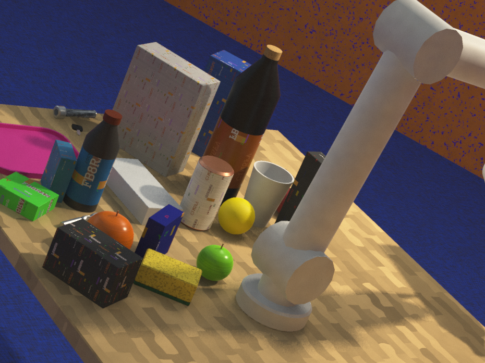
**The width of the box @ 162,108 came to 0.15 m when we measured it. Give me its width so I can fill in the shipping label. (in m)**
0.15 m

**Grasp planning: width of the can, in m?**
0.06 m

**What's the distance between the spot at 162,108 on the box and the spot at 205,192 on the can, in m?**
0.21 m

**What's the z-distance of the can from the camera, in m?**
2.21 m

